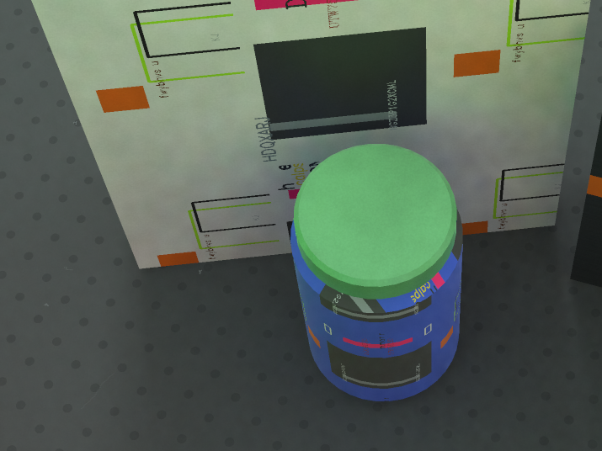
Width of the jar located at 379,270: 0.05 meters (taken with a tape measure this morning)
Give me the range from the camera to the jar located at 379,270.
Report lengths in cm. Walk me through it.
Actual span ≈ 5.0 cm (as stated)
Endpoints: (295, 272), (460, 272)
Apparent span = 460 − 295 = 165 px
Focal length ≈ 1460 px
Depth = focal length × actual span / apparent span = 1460 × 5.0 / 165 = 44.2 cm
